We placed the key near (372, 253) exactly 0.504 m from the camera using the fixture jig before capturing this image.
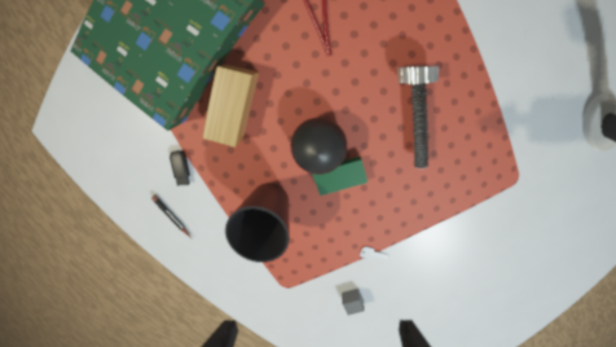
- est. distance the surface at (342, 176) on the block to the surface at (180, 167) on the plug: 0.238 m
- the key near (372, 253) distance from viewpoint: 0.504 m
